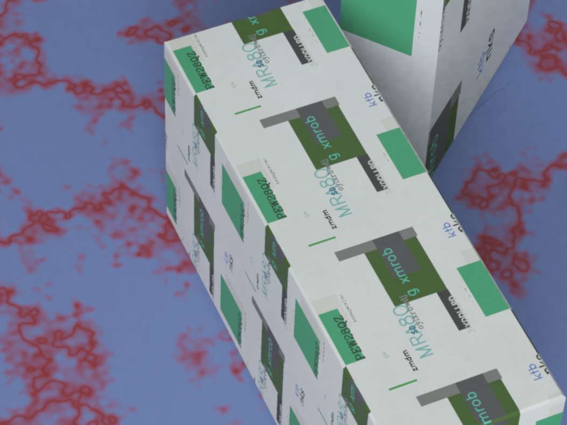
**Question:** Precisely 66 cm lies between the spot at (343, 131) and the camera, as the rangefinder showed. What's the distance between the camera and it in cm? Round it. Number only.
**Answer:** 66

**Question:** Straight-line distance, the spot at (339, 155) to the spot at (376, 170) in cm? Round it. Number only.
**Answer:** 1

